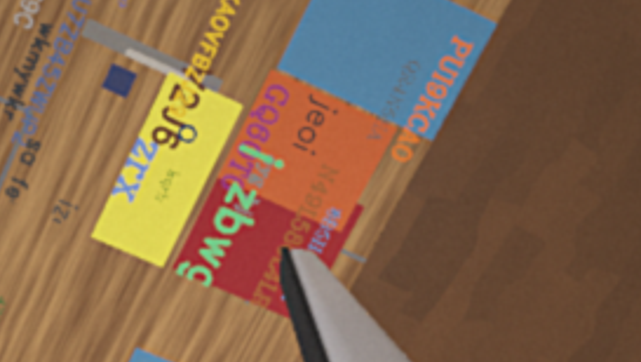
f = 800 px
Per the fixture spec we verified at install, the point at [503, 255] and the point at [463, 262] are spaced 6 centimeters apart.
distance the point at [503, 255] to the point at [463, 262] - 6 centimeters
